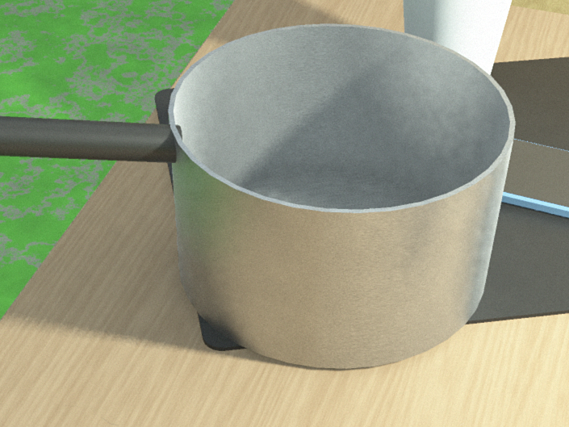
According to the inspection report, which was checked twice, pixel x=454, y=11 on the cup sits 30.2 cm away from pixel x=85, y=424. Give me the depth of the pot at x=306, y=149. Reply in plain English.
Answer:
The camera is 67.3 cm from the pot at x=306, y=149.
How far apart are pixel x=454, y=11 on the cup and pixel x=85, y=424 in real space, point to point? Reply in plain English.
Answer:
It's 30.2 cm, as stated.
